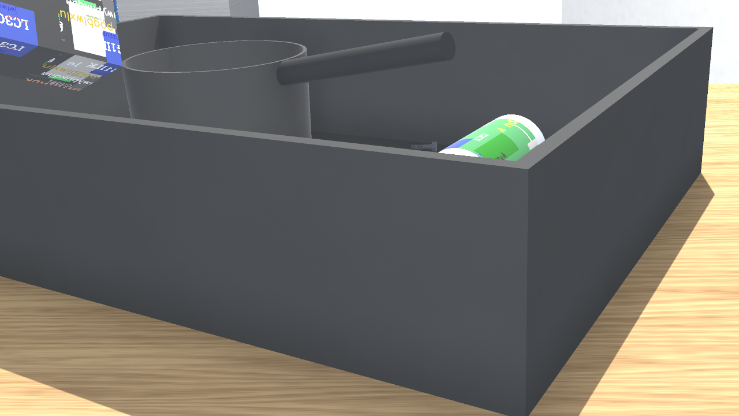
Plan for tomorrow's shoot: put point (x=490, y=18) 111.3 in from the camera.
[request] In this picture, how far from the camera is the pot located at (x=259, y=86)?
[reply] 28.2 in
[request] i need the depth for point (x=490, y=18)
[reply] 150.9 in
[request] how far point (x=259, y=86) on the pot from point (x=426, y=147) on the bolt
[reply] 6.7 in
